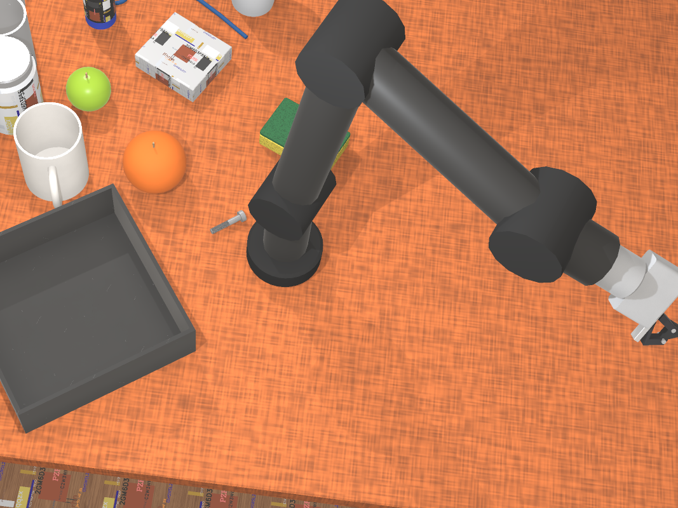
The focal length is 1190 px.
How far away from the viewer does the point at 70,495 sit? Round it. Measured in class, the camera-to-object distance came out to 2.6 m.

2.6 m

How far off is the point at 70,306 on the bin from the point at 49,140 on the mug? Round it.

0.3 m

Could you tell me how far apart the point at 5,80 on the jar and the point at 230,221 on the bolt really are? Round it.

0.4 m

